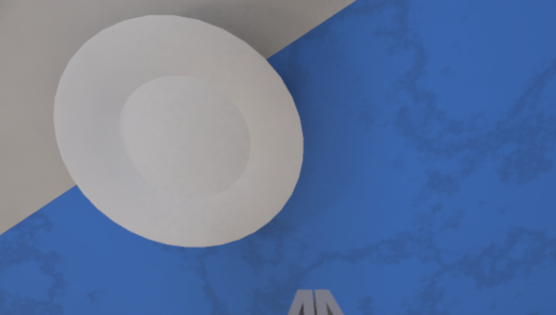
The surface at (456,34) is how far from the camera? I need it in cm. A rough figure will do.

Approximately 21 cm.

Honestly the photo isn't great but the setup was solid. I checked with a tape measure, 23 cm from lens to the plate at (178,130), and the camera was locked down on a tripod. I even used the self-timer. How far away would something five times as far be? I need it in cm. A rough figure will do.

115 cm.

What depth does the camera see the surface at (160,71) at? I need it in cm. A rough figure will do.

Approximately 21 cm.

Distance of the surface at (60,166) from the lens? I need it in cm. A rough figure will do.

Approximately 25 cm.

